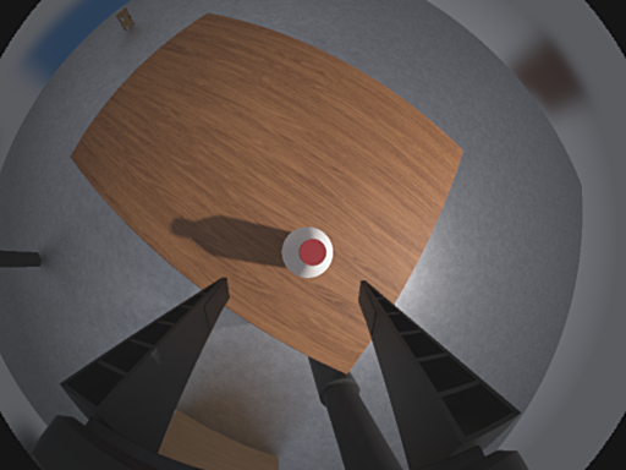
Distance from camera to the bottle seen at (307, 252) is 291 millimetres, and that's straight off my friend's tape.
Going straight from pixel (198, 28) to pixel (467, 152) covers 2478 millimetres.
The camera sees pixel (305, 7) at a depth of 1771 millimetres.
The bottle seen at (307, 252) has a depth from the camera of 291 millimetres.
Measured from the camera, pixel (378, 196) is 547 millimetres away.
